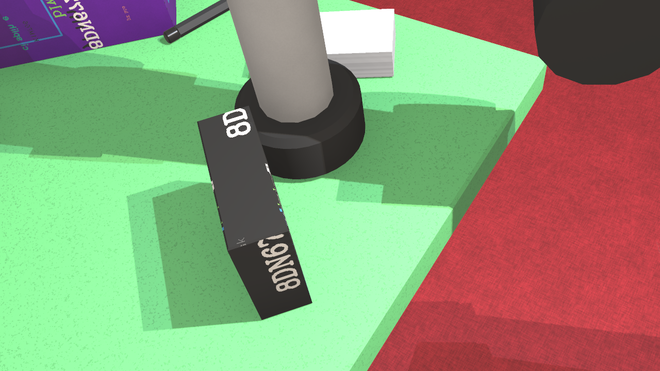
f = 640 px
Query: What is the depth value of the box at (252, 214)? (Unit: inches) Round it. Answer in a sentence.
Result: Its depth is about 11 inches.
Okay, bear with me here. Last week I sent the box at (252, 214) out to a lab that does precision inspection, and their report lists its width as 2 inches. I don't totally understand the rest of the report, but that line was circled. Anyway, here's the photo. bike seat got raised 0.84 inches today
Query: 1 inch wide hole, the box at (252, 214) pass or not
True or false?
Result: false
